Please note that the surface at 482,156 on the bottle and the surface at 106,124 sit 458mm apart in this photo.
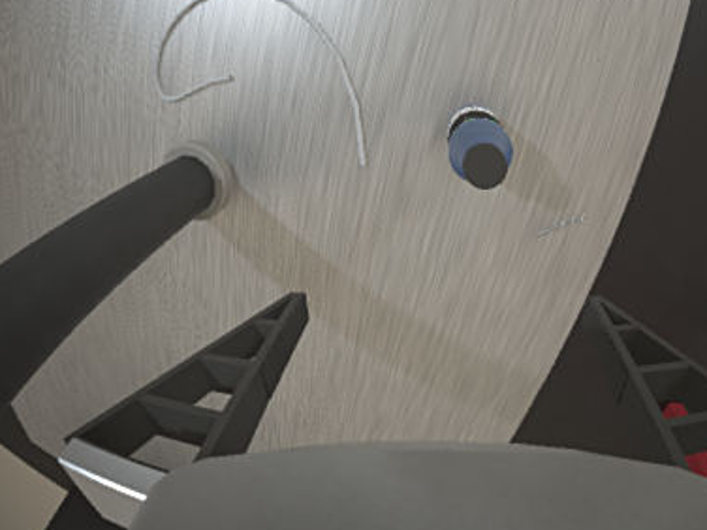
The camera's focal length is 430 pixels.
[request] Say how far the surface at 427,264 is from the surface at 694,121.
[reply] 1190mm
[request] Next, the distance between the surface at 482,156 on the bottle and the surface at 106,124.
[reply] 458mm
